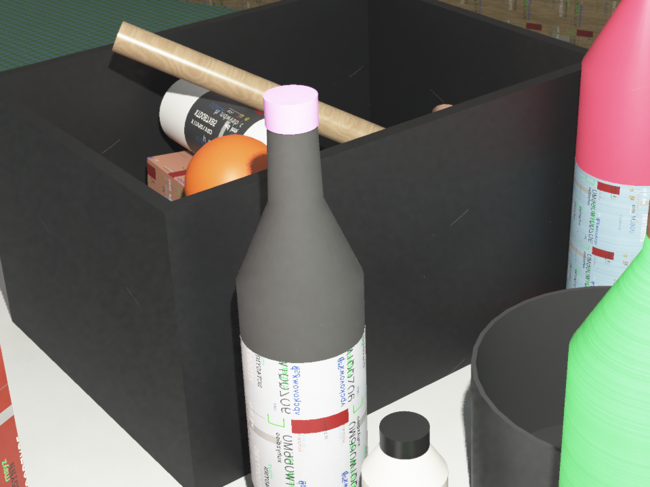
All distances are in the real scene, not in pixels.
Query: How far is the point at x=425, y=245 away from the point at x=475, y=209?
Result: 5.1 centimeters
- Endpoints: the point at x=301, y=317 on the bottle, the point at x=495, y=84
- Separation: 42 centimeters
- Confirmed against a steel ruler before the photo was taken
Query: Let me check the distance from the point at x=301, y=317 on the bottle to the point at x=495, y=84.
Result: 42 centimeters
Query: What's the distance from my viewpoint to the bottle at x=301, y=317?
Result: 68.5 centimeters
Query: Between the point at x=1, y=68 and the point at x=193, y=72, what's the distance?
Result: 308.1 centimeters
